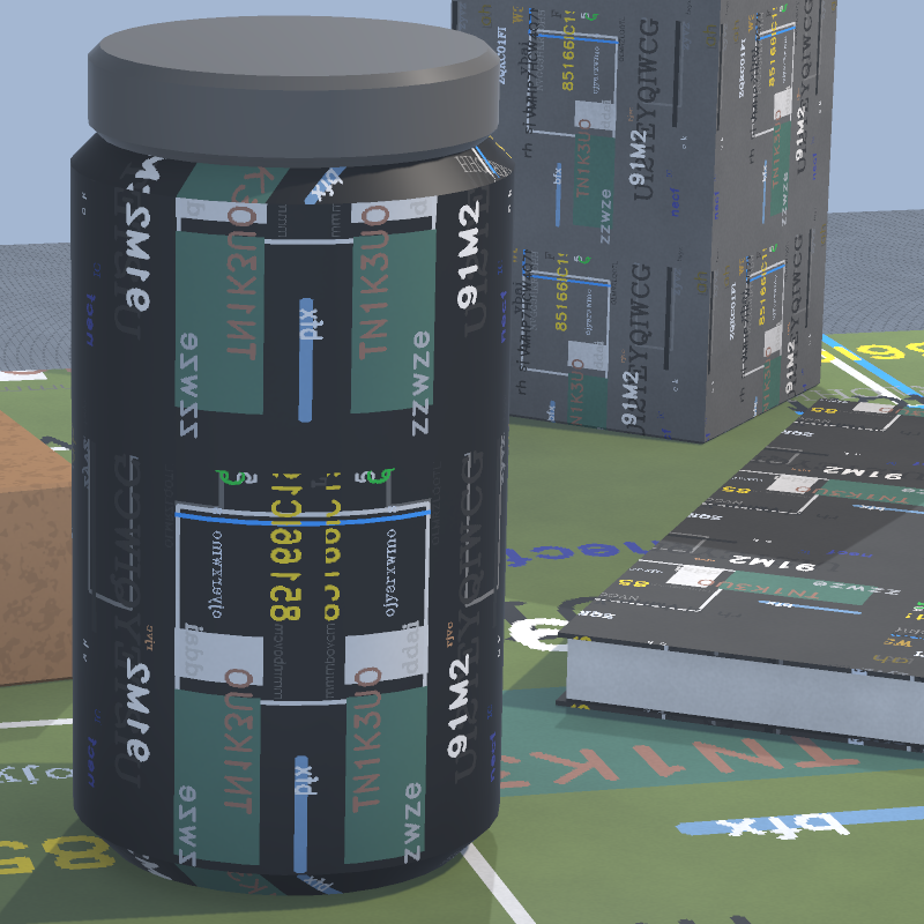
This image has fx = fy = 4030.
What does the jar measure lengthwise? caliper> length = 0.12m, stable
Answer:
0.12m.
